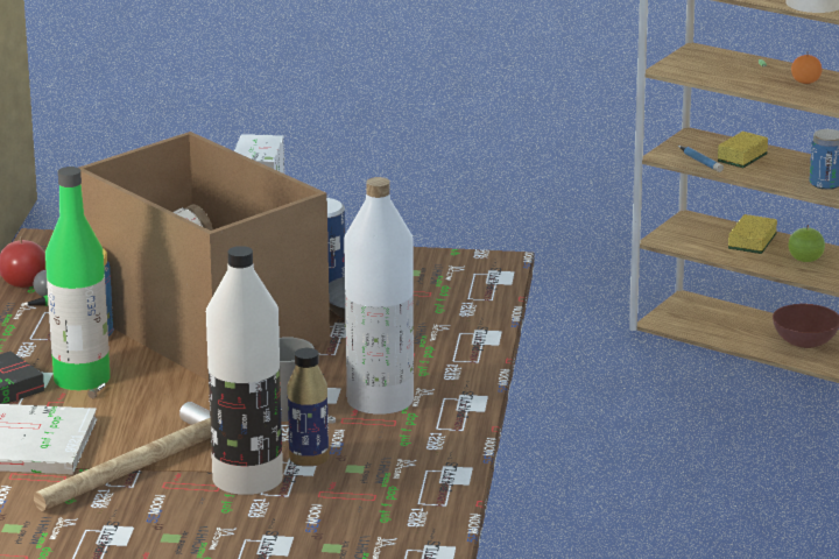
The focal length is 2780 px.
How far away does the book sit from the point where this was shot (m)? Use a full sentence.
The camera depth at the book is 3.54 metres.
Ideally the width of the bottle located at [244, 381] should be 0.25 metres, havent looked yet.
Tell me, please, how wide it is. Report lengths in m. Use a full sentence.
Edge to edge, the bottle located at [244, 381] spans 0.09 metres.
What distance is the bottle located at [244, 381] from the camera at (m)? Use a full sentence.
The distance from the camera to the bottle located at [244, 381] is 3.37 metres.
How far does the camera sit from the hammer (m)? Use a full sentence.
The range from the camera to the hammer is 3.47 metres.
